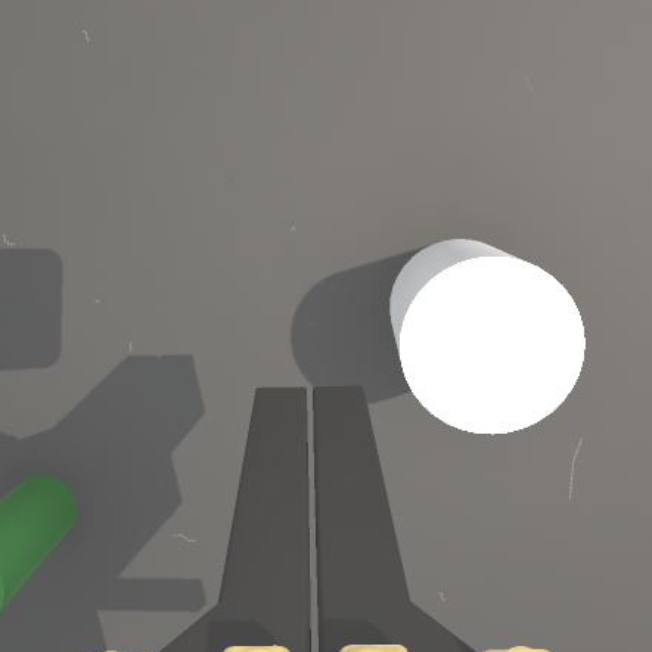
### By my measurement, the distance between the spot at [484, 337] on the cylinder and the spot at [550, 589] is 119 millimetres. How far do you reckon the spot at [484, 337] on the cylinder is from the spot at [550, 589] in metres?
0.119 m

